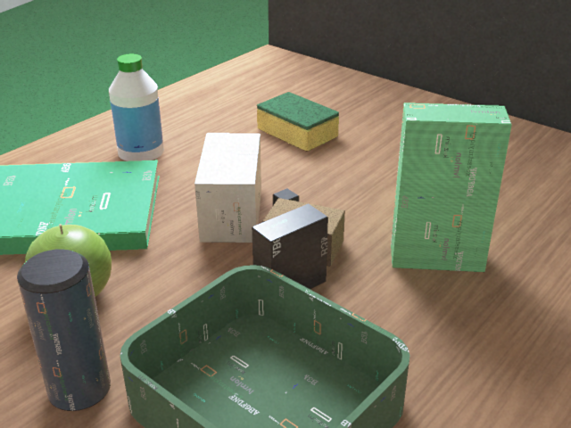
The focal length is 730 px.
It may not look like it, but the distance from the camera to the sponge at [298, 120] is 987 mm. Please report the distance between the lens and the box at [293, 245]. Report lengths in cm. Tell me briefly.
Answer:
The camera is 69.9cm from the box at [293, 245].
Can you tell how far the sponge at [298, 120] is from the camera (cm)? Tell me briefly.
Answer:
The camera is 98.7cm from the sponge at [298, 120].
